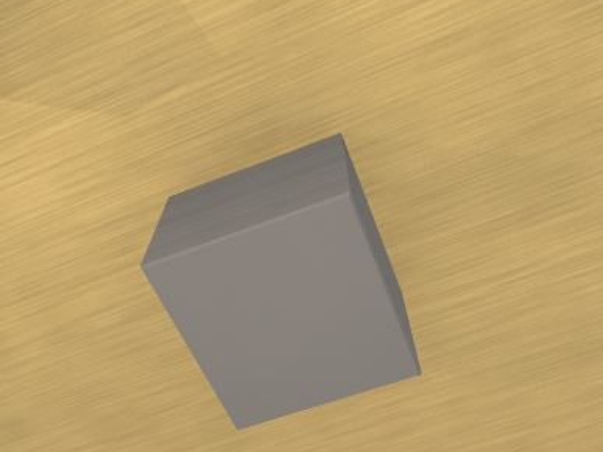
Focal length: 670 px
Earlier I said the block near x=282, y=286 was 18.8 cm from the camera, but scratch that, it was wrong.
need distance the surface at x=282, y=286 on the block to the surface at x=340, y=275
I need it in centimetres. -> ~1.4 cm
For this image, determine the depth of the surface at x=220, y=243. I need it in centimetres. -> Maybe 15.5 cm.
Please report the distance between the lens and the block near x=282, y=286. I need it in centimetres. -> About 16 cm.
